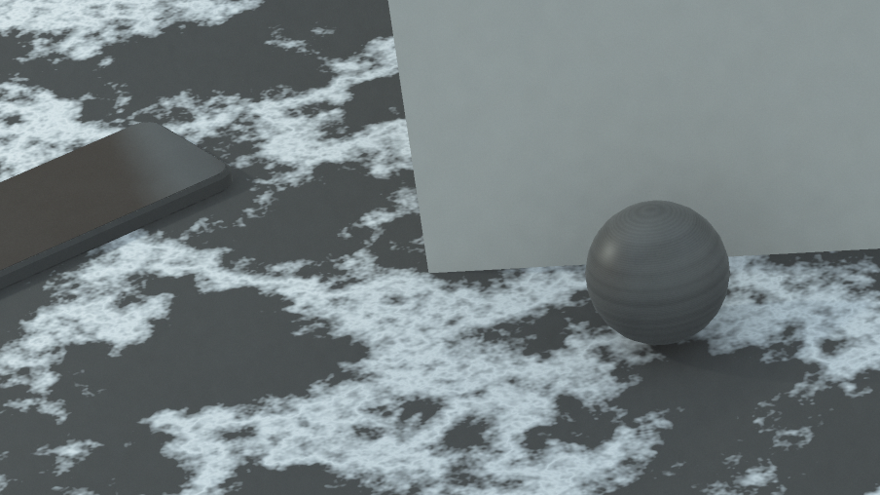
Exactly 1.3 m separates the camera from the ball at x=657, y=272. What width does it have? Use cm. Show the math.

Depth ~ 130.0 cm (your figure)
Edge pixels: (587, 262), (727, 282)
Size in the image = sqrt((727 - 587)**2 + (282 - 262)**2) = 141 px
Focal length ~ 4550 px
True size = depth * size in the image / focal length = 130.0 * 141 / 4550 = 4.0 cm
